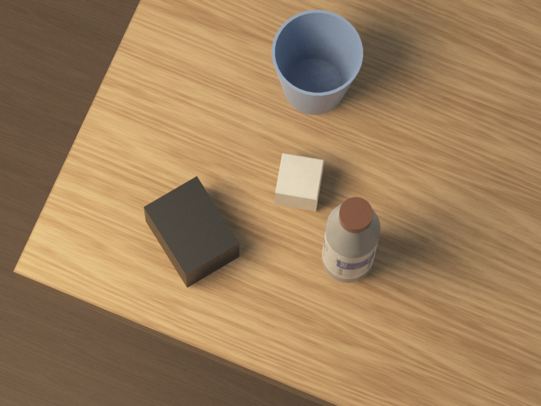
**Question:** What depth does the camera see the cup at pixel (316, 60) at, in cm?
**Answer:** 210 cm.

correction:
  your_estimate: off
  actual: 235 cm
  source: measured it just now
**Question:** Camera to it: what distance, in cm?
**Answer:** 235 cm.

